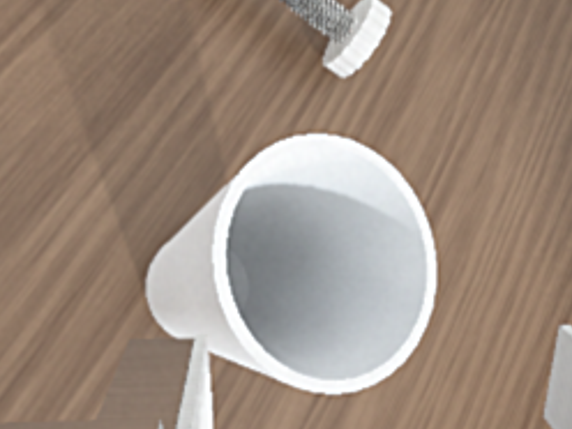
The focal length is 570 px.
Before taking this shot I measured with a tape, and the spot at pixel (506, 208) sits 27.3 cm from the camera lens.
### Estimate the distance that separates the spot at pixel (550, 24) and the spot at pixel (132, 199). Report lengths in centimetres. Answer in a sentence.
Taking depth into account, the spot at pixel (550, 24) and the spot at pixel (132, 199) are 24.8 cm apart.

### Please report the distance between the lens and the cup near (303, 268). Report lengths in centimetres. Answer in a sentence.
Seen from the camera, the cup near (303, 268) lies at a depth of 17.2 cm.

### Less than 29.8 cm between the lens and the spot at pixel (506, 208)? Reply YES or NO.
YES

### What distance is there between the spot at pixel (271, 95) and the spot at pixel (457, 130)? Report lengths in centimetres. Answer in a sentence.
A straight line from the spot at pixel (271, 95) to the spot at pixel (457, 130) would be 9.6 cm long.

